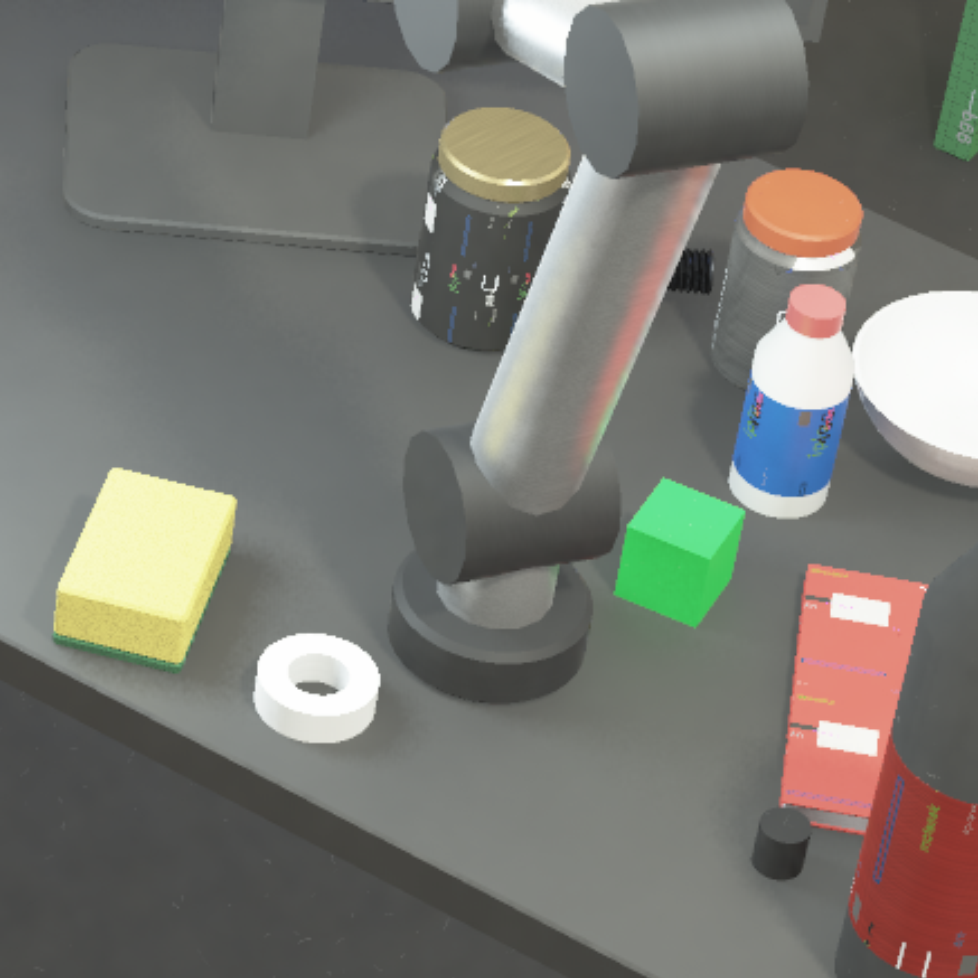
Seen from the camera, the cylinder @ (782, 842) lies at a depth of 2.6 meters.
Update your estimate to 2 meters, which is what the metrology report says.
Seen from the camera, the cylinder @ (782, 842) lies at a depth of 2 meters.
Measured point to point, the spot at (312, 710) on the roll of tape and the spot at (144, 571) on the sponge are 0.1 meters apart.
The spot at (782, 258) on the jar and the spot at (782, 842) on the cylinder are 0.3 meters apart.
